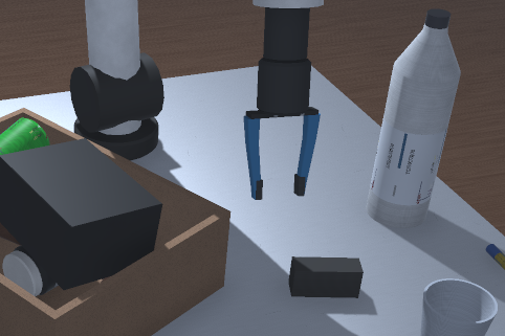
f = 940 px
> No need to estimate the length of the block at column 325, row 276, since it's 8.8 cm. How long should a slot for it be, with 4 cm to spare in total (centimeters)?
12.8
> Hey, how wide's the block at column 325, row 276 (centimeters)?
4.8
